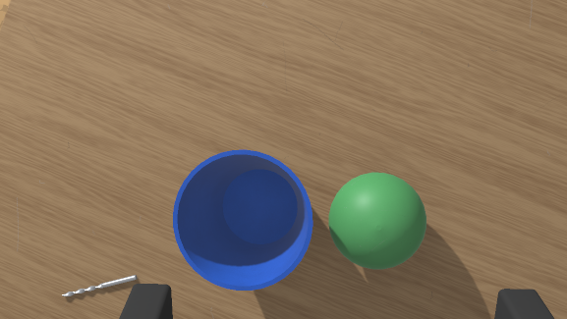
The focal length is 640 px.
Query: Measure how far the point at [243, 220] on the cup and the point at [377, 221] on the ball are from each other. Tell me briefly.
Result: About 11.7 cm apart.
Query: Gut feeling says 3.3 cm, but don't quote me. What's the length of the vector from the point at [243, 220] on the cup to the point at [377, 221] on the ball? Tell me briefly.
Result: ~11.7 cm
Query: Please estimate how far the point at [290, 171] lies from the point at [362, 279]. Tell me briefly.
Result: That's roughly 12.6 cm.
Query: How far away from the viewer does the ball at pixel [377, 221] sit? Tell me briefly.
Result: I'd estimate 40.5 cm.
